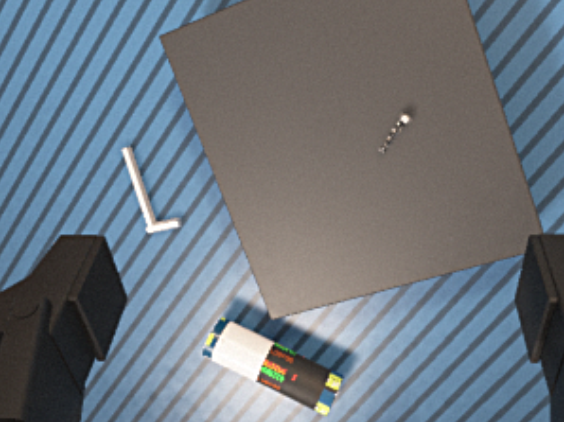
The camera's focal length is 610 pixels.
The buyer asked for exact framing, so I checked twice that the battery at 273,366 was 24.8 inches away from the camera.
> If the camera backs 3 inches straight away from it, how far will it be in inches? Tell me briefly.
That would be 27.8 inches.
